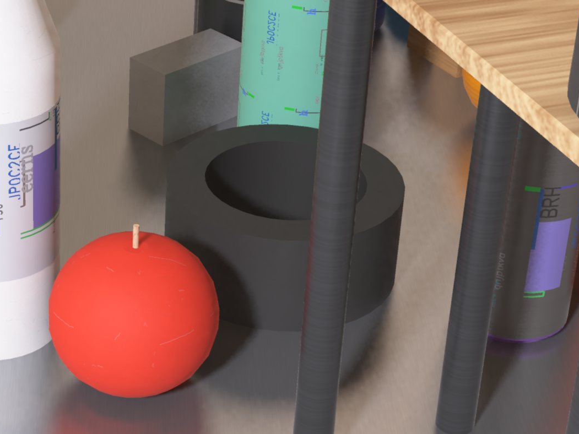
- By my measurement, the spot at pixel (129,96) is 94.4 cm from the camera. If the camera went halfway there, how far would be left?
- It works out to 47.2 cm.
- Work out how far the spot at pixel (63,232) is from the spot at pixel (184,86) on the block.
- Straight line: 12.3 cm.
